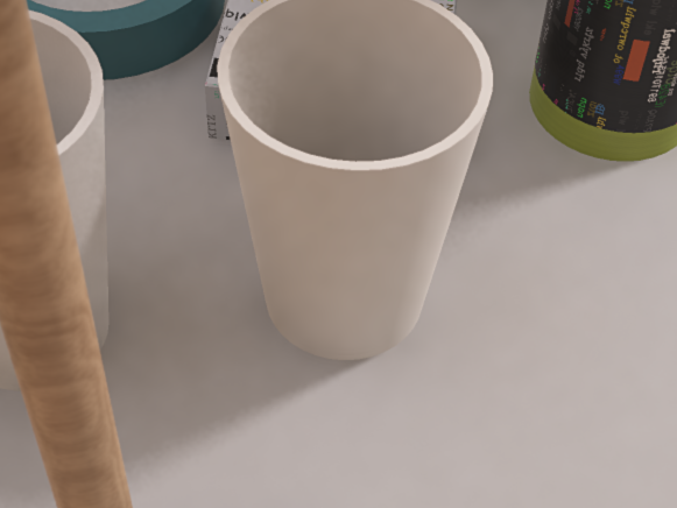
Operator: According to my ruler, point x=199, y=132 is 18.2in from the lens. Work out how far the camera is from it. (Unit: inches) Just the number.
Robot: 18.2
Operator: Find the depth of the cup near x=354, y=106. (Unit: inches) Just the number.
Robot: 15.3
